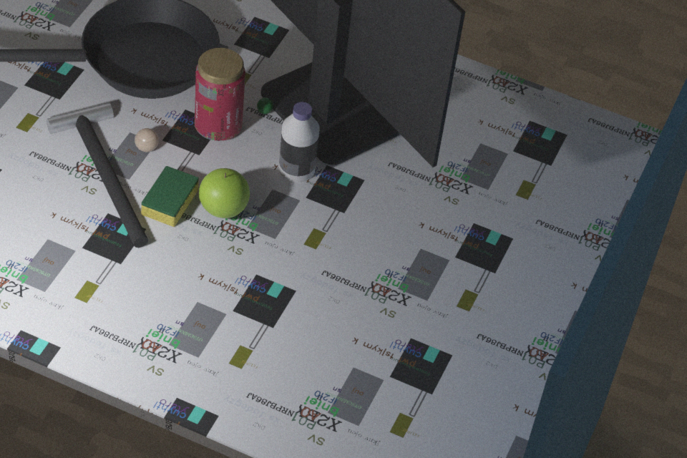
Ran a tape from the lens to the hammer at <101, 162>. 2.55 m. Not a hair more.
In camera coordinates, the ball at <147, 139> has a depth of 2.58 m.
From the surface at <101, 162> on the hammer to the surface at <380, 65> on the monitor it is 0.44 m.
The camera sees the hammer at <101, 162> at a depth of 2.55 m.
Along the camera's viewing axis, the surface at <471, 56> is 3.92 m out.
